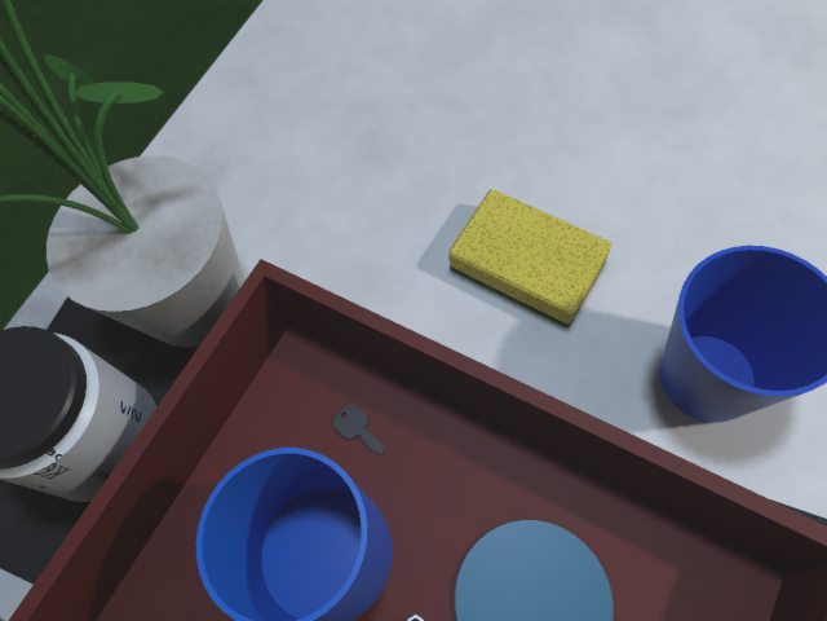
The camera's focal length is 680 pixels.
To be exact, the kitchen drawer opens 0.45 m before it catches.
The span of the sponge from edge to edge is 0.07 m.
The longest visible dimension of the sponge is 0.1 m.
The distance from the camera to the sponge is 0.48 m.
